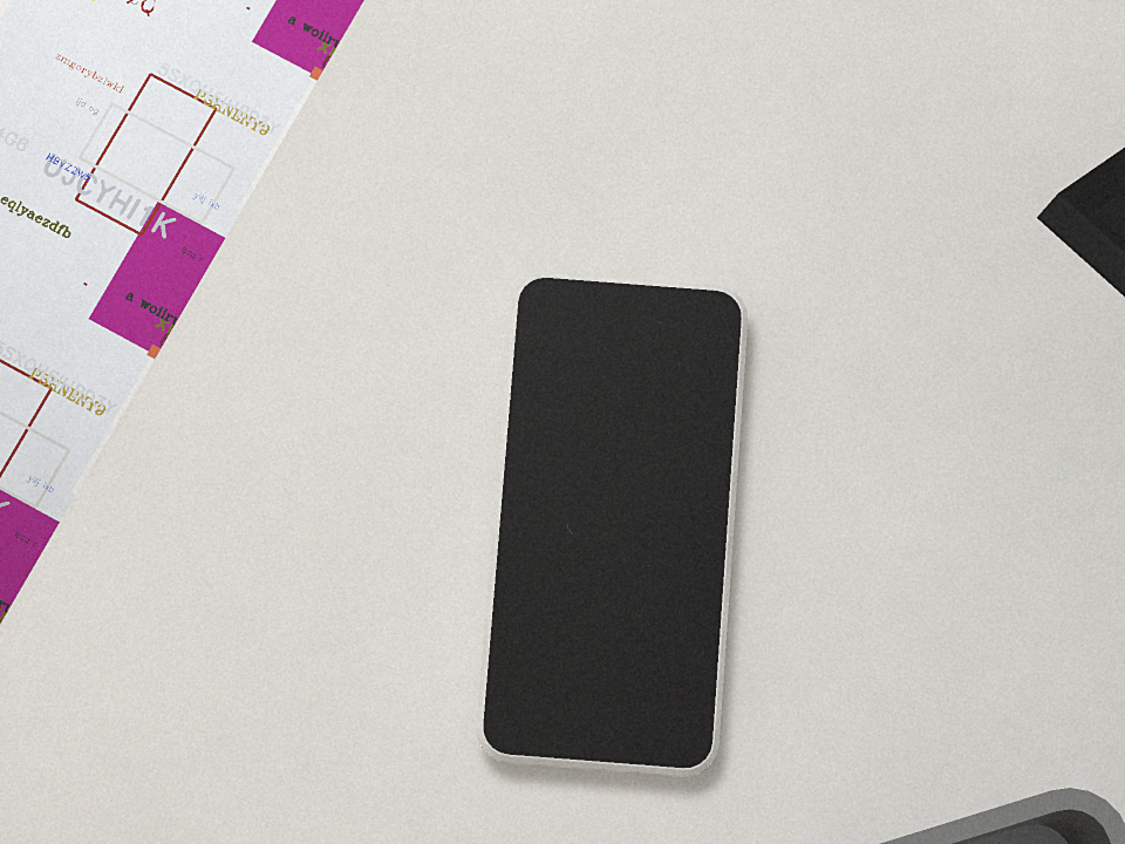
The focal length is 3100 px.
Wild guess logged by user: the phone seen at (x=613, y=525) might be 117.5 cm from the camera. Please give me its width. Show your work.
Depth ~ 90.2 cm
Edges: (493, 515), (733, 533)
Apparent span = sqrt((733 - 493)**2 + (533 - 515)**2) = 241 px
Actual span = depth * apparent span / focal length = 90.2 * 241 / 3100 = 7.0 cm
